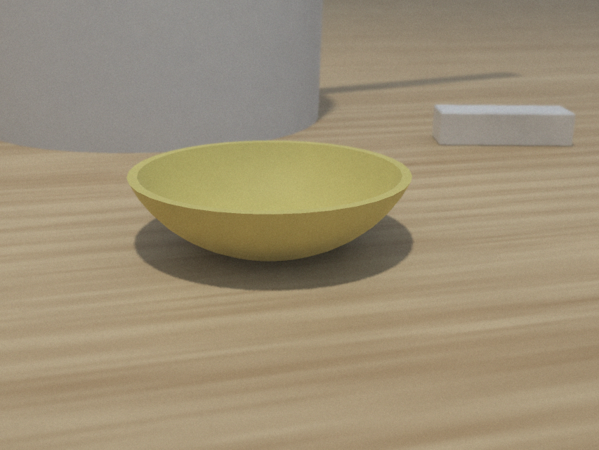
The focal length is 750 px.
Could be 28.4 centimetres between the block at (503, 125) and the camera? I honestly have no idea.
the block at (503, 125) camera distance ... 36.8 centimetres.
